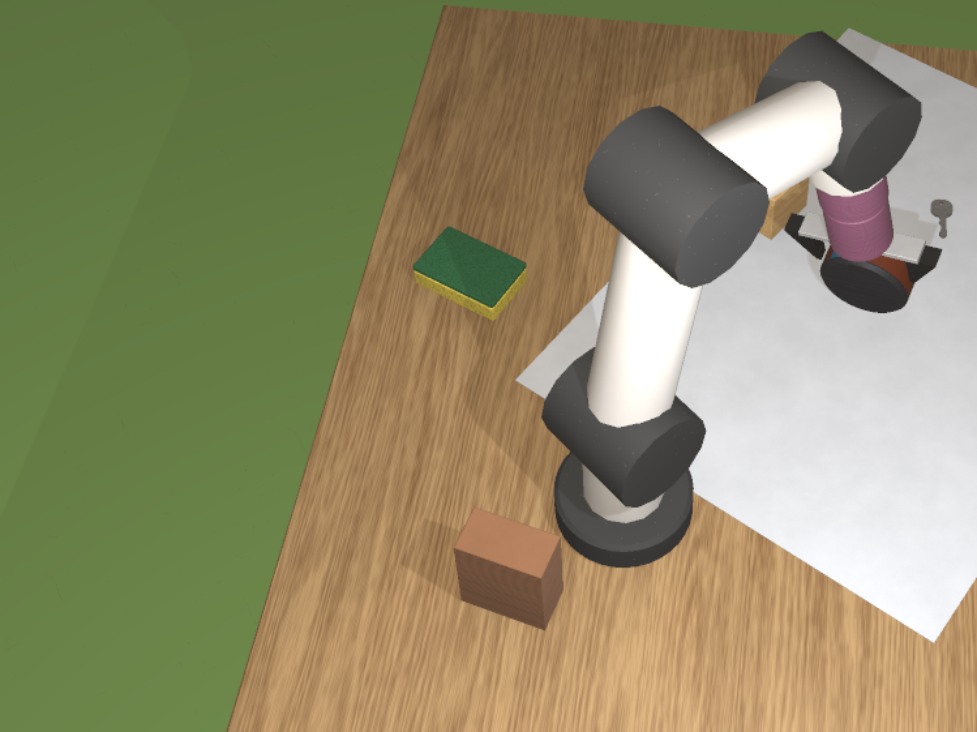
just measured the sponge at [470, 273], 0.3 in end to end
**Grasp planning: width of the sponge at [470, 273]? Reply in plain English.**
The sponge at [470, 273]: about 0.2 feet.

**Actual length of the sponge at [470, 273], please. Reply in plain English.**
It looks closer to 0.3 feet, so I'd double-check that 0.3 in.

